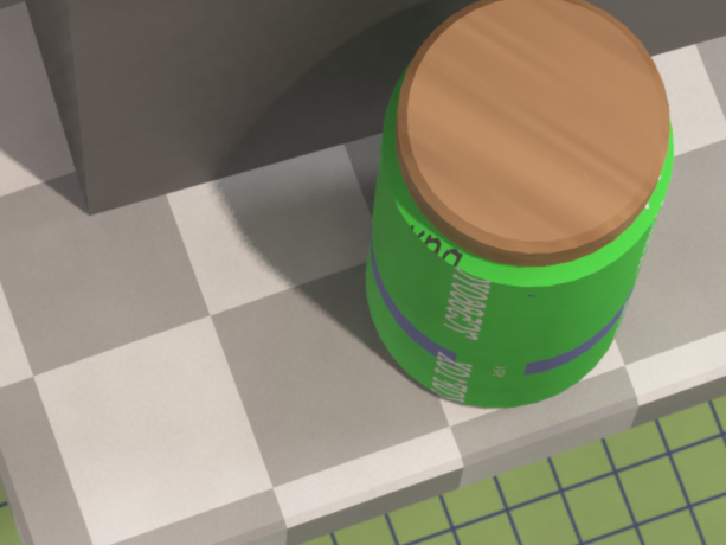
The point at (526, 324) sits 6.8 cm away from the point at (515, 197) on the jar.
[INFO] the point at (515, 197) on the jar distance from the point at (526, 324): 6.8 cm
